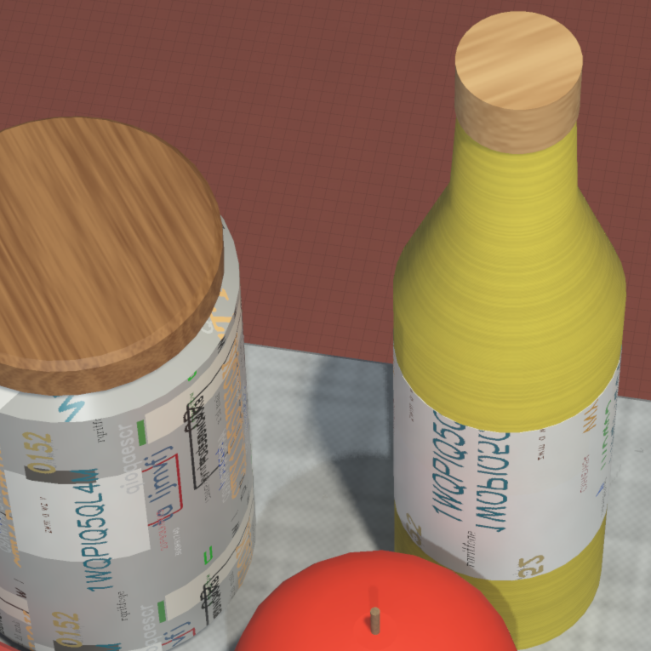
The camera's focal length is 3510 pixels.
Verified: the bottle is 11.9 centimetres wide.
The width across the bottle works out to 11.9 centimetres.
